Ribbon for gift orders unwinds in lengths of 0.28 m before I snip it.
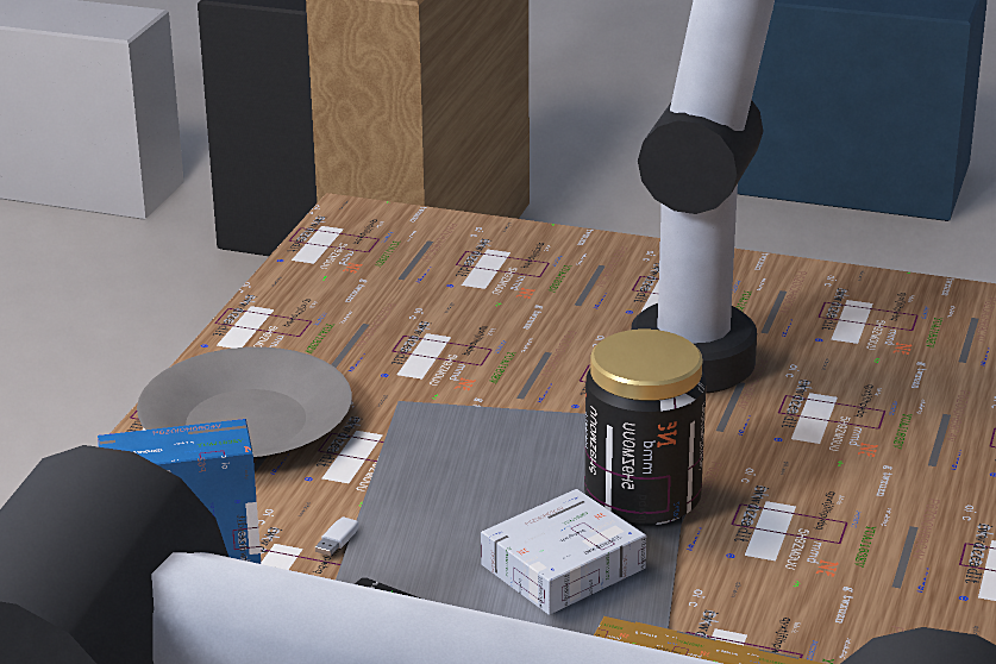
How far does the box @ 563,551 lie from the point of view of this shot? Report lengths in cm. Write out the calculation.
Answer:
Real size ≈ 9.1 cm
Opposite edges: (501, 579), (626, 522)
Size in the image = √((626 - 501)² + (579 - 522)²) = 137 px
Focal length ≈ 2180 px
Depth = focal length × real size / size in the image = 2180 × 9.1 / 137 = 144.8 cm
